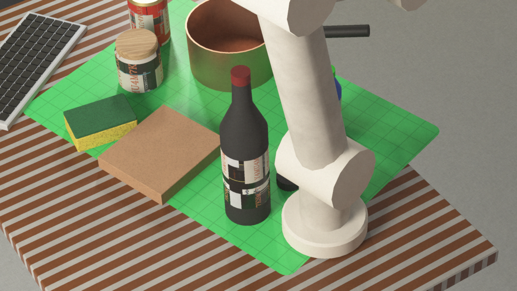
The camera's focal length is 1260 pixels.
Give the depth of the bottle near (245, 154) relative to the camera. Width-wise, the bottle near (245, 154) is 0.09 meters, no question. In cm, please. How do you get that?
Actual size = 9.0 cm (given)
Endpoints: (220, 146), (268, 144)
Size in the image = sqrt((268 - 220)^2 + (146 - 144)^2) = 48 px
Depth = focal length * actual size / size in the image = 1260 * 9.0 / 48 = 236.2 cm
